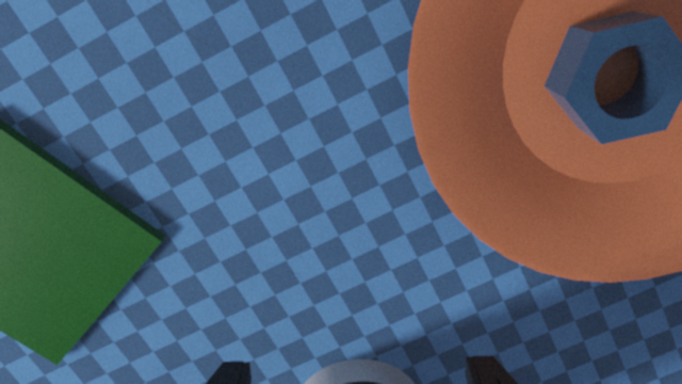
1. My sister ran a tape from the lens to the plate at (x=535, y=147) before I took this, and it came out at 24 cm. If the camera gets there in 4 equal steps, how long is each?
6 cm
